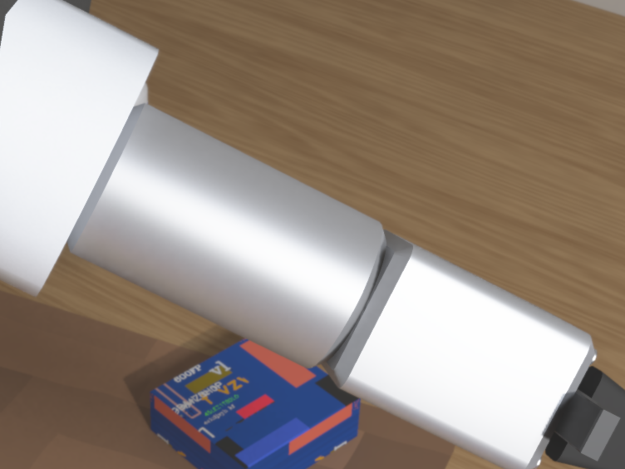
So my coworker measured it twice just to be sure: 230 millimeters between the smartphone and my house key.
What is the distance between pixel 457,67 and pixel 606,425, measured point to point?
~745 millimeters
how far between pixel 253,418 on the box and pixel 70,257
~207 millimeters
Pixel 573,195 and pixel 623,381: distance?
~181 millimeters
